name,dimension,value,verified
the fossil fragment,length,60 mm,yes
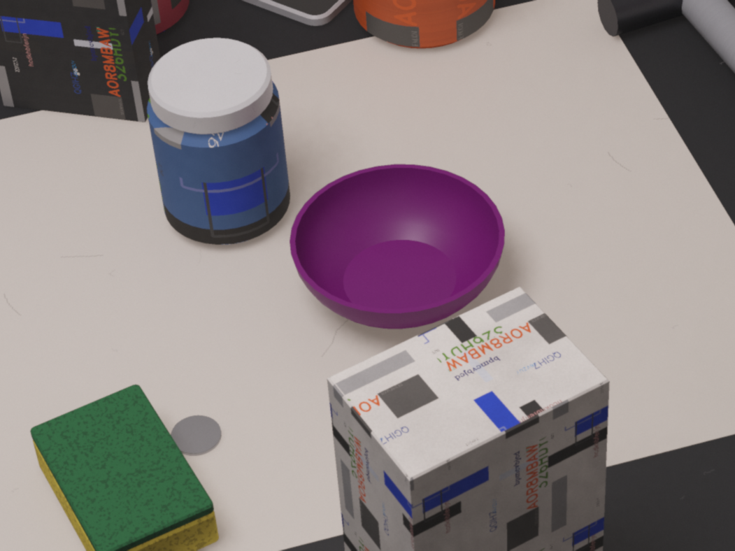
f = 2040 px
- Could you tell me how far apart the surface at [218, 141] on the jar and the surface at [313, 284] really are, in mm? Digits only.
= 92
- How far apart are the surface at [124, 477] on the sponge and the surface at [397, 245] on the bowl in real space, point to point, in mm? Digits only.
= 222
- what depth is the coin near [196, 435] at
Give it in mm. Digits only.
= 1021
